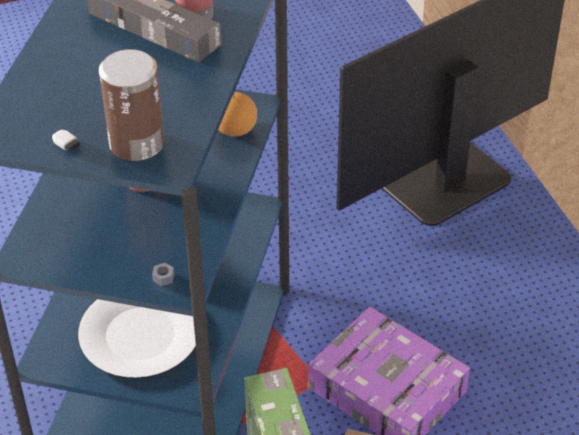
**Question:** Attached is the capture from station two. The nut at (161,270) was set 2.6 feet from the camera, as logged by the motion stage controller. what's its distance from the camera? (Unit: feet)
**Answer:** 2.6

